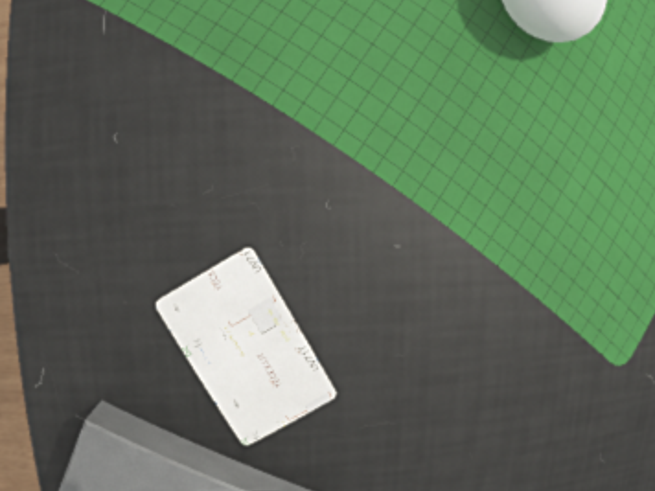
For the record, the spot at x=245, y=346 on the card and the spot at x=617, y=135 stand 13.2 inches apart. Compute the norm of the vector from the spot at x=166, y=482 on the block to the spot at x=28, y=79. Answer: Approximately 11.5 inches
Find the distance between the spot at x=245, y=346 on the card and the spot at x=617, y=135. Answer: 13.2 inches
